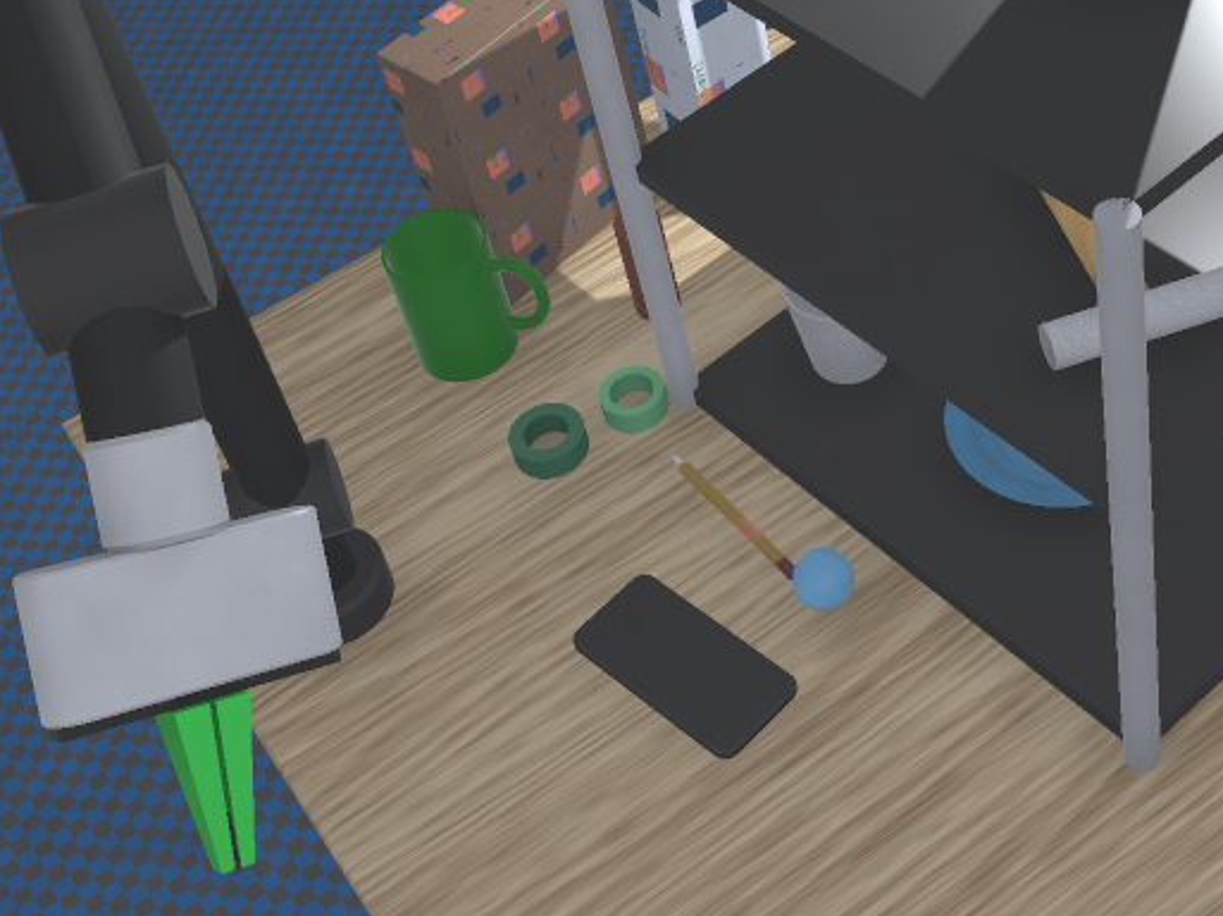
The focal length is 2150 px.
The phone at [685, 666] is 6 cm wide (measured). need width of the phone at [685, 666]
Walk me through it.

True size: about 6.0 cm (from the question)
Answer: 6.0 cm
